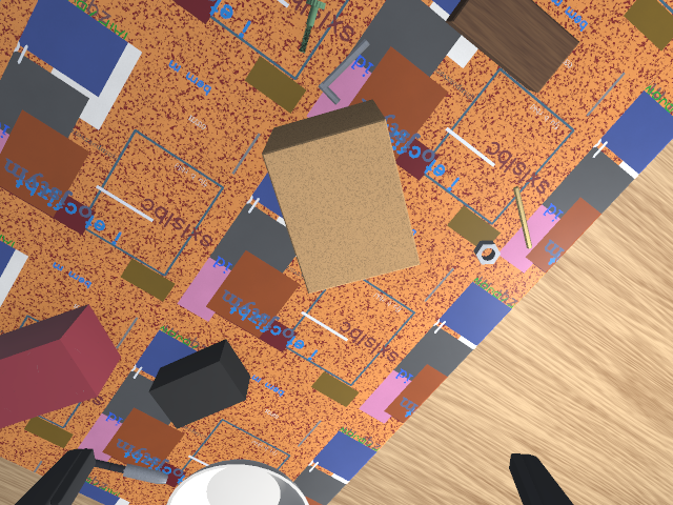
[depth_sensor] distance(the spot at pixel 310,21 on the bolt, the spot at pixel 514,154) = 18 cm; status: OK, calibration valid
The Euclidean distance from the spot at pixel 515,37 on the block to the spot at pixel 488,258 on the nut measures 17 cm.
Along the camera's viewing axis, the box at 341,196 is 34 cm out.
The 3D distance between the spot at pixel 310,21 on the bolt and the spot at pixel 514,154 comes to 18 cm.
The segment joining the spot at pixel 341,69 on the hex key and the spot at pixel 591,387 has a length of 120 cm.
